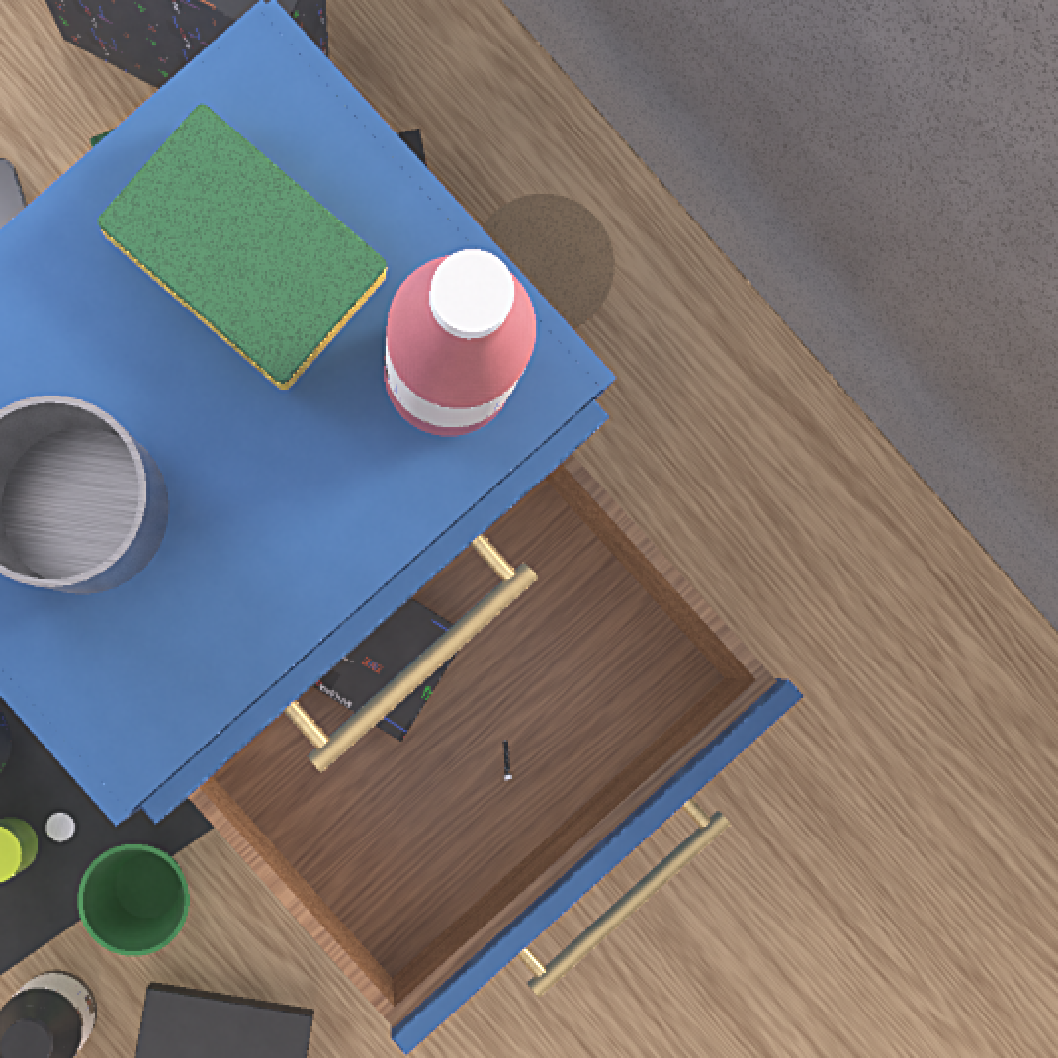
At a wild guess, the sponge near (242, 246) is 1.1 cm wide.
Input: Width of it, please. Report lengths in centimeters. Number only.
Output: 7.5
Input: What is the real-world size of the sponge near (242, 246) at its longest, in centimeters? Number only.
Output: 11.6
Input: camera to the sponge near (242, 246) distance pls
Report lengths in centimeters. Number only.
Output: 101.2
